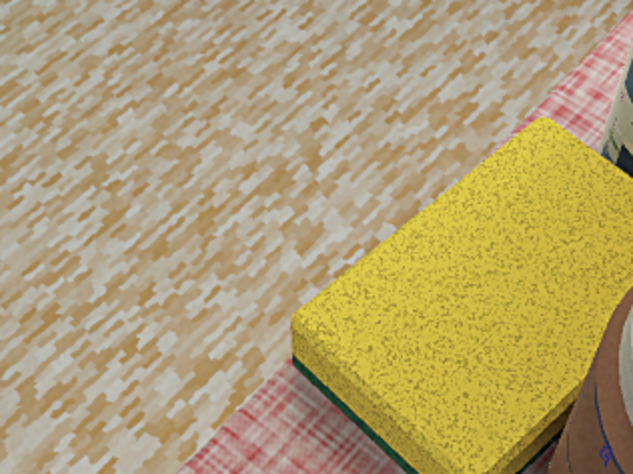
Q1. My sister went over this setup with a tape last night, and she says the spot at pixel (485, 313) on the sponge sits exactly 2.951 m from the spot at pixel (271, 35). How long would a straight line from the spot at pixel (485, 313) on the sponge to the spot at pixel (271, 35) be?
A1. 2.951 m

